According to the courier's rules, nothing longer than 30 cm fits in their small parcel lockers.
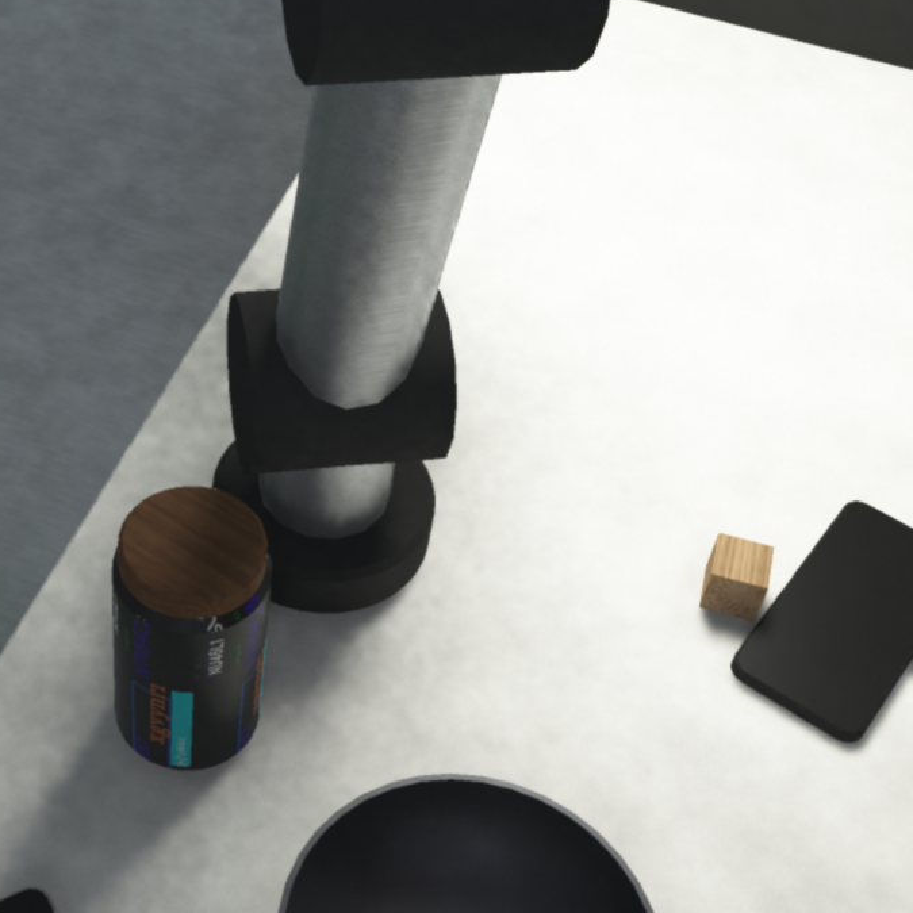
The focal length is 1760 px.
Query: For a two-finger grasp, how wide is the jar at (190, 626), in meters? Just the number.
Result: 0.069
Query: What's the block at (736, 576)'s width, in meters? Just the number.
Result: 0.033
